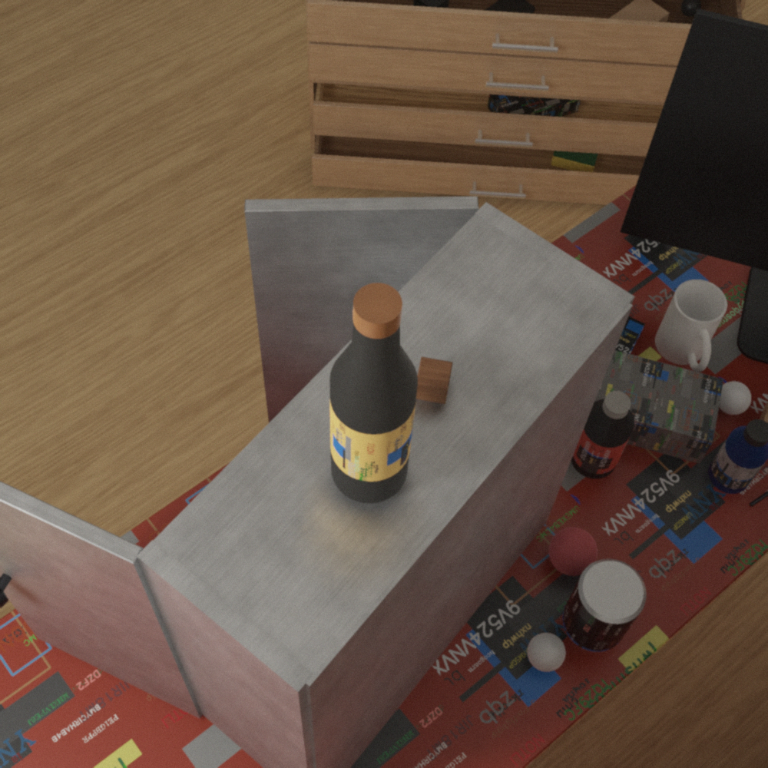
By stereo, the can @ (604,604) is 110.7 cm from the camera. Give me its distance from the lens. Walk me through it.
Distance from the camera: about 110.7 cm (given)
So the depth is 110.7 cm.
